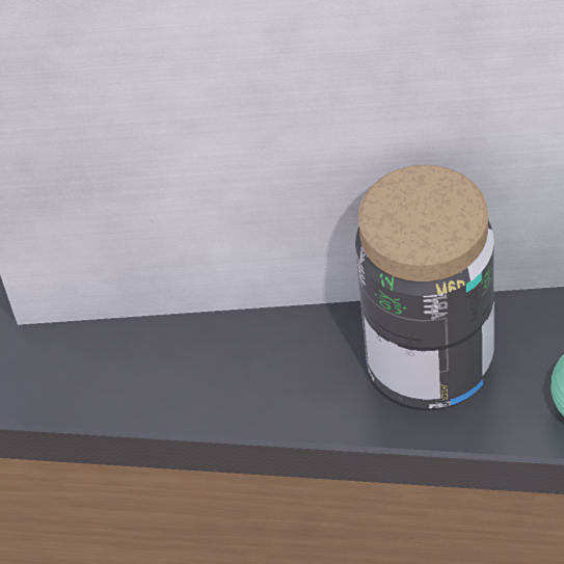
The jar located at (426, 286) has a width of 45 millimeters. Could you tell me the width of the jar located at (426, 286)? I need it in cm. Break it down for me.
True size = 4.5 cm (your figure)
Answer: 4.5 cm
